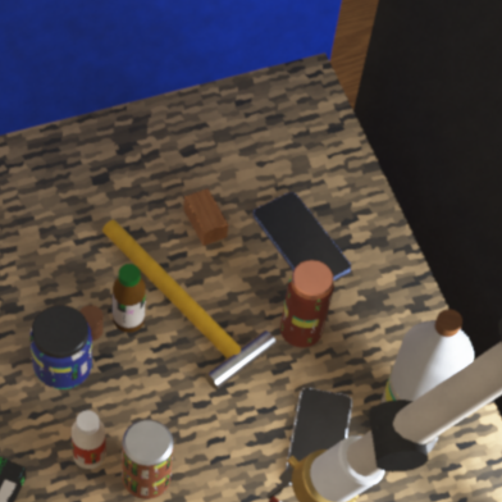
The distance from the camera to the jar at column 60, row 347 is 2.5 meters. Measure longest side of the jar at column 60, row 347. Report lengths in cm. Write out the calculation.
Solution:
Distance from the camera ≈ 250.0 cm (given)
Edges: (57, 305), (64, 388)
Size in pixels = √((64 − 57)² + (388 − 305)²) = 83 px
Focal length ≈ 1470 px
True size = distance from the camera × size in pixels / focal length = 250.0 × 83 / 1470 = 14.1 cm
